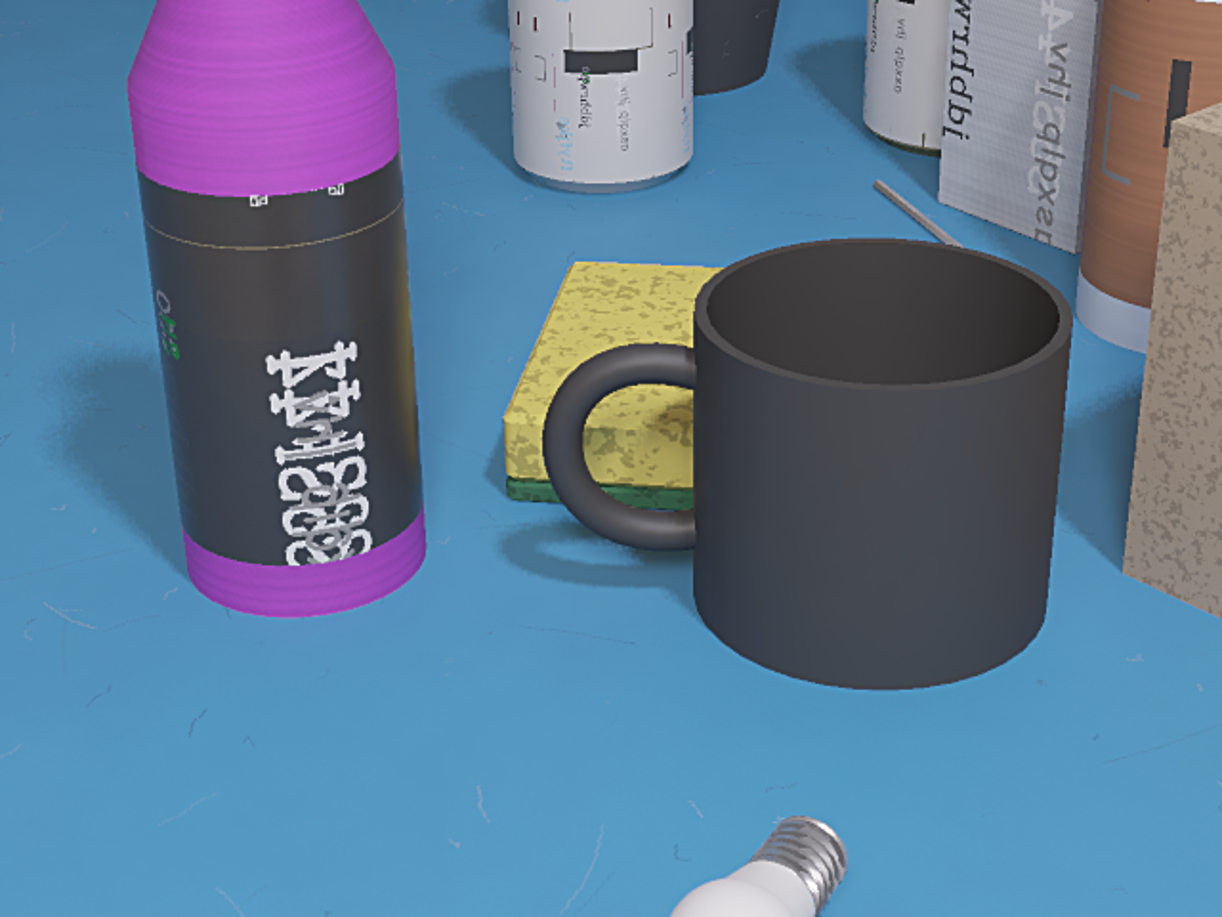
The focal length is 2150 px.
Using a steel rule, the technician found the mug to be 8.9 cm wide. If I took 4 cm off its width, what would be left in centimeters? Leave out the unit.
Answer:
4.9
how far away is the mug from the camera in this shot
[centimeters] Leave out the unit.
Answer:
35
